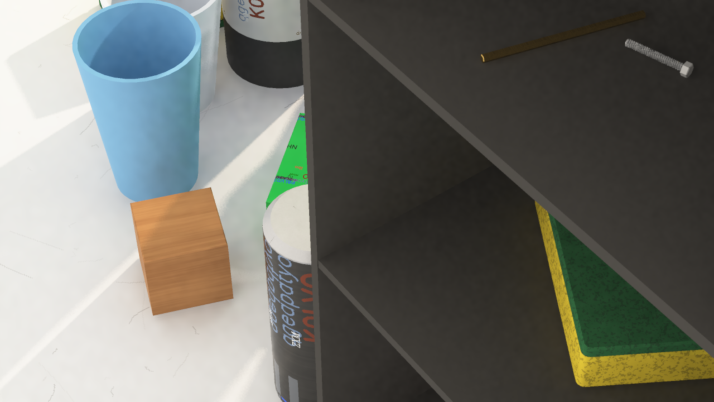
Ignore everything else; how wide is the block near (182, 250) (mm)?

About 48mm

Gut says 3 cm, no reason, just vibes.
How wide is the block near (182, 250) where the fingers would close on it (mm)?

About 48mm

